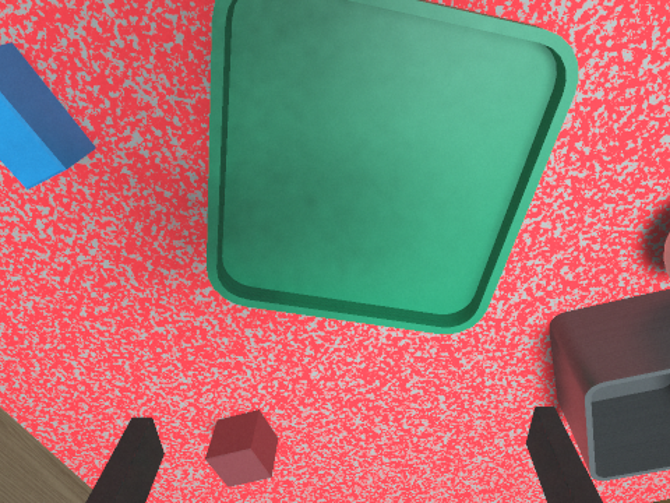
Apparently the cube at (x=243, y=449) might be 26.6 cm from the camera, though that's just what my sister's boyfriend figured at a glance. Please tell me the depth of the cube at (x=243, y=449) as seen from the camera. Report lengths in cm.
35.9 cm
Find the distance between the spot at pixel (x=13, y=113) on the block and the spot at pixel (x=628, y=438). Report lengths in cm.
42.3 cm
